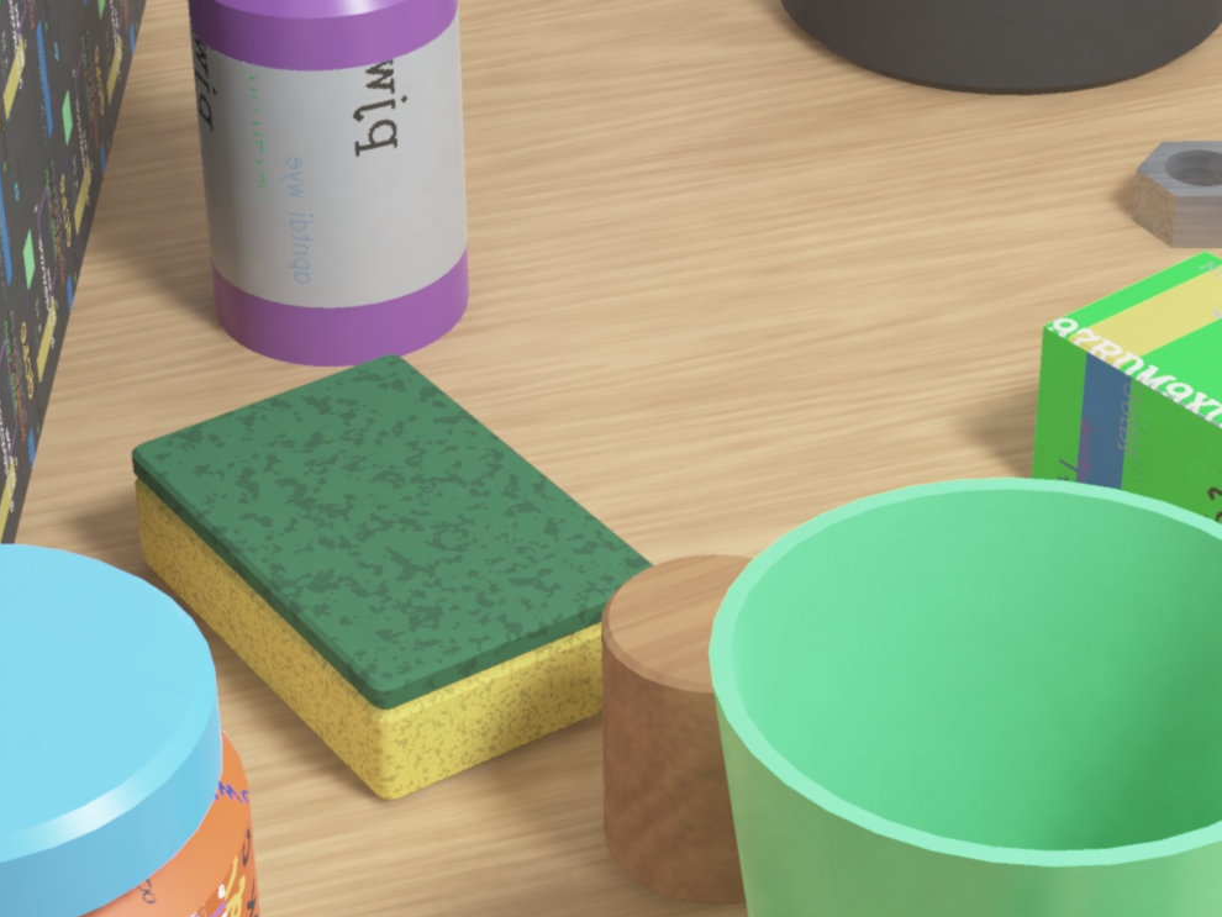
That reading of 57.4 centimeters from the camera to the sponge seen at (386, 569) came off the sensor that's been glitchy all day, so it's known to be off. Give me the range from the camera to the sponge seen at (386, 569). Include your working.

Physical span ≈ 6.7 cm
Opposite edges: (266, 681), (504, 443)
Apparent span = √((504 − 266)² + (681 − 443)²) = 337 px
Focal length ≈ 3380 px
Depth = focal length × physical span / apparent span = 3380 × 6.7 / 337 = 67.2 cm
